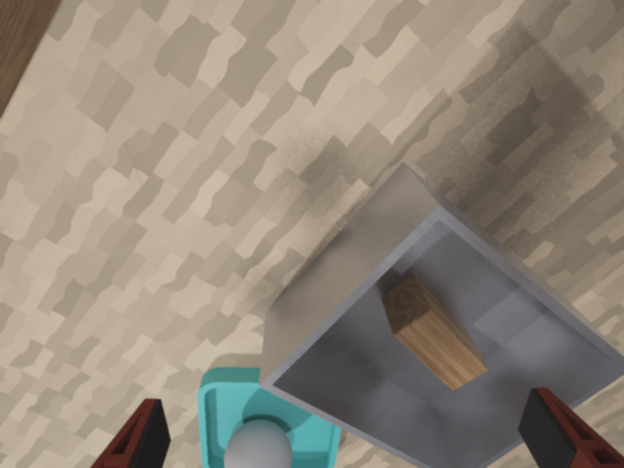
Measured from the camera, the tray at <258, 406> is 41cm away.
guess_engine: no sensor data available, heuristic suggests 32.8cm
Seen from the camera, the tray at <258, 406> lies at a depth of 41cm.
